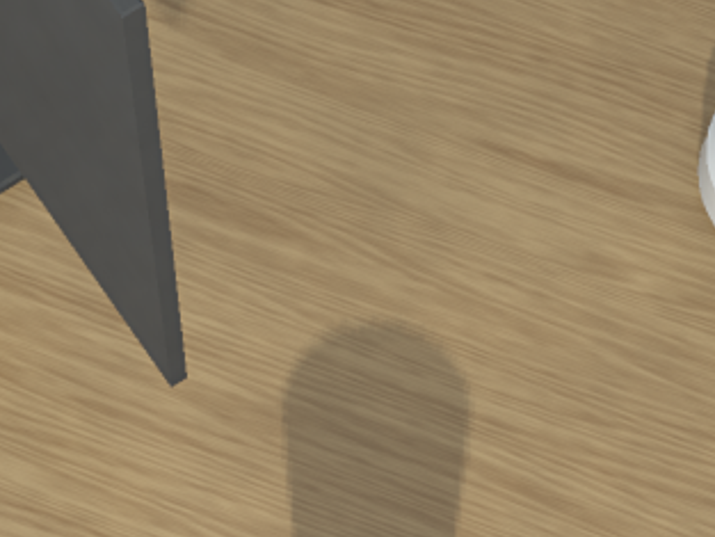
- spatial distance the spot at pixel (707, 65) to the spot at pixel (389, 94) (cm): 16
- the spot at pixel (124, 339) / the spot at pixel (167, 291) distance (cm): 27.1
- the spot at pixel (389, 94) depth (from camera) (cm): 131.1
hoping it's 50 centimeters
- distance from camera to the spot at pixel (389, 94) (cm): 131.1
